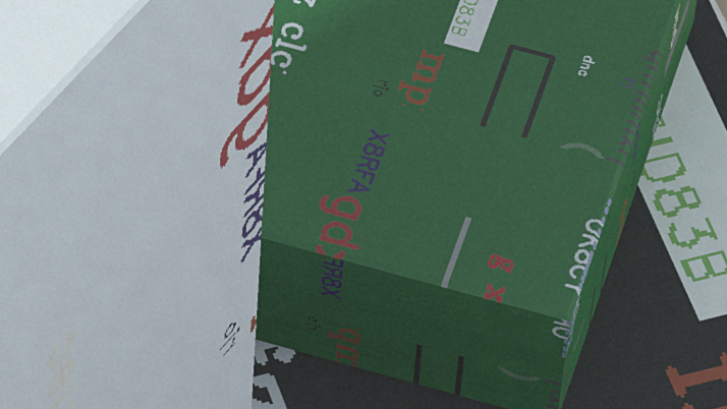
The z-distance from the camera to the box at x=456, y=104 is 83.8 centimeters.
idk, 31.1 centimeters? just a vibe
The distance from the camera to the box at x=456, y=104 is 83.8 centimeters.
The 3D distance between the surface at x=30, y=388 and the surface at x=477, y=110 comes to 14.9 centimeters.
